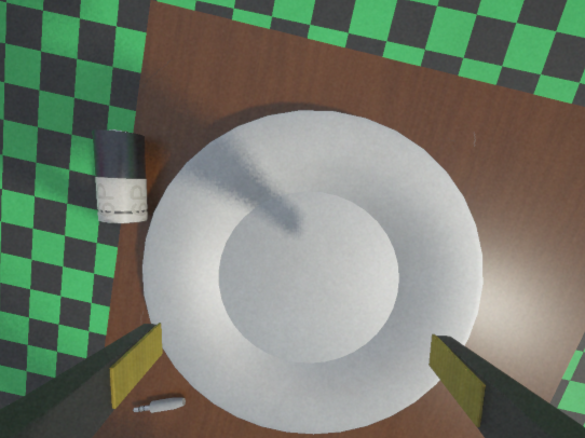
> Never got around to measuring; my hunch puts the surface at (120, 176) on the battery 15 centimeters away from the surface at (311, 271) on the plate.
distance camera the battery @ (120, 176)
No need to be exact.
16 centimeters.
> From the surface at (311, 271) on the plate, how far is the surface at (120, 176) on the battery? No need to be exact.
12 centimeters.
